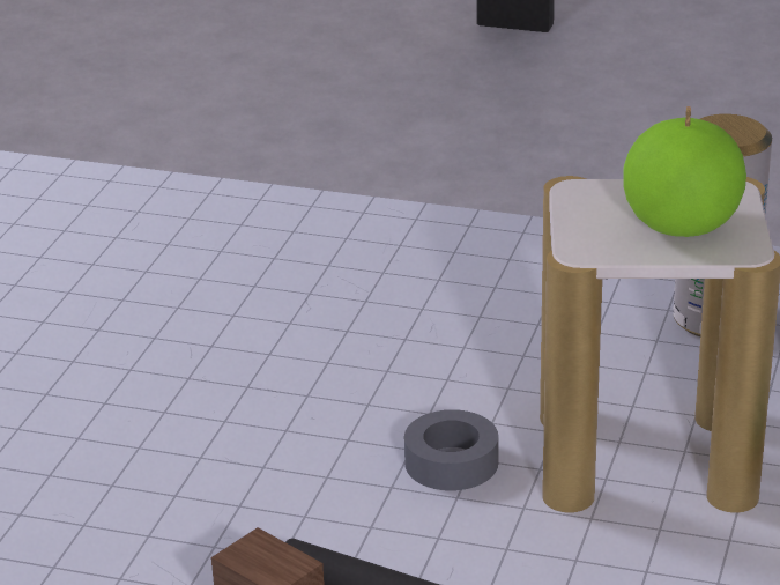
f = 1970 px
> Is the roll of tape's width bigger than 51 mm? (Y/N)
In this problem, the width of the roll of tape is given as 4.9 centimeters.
N.
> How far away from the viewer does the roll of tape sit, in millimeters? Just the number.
1033
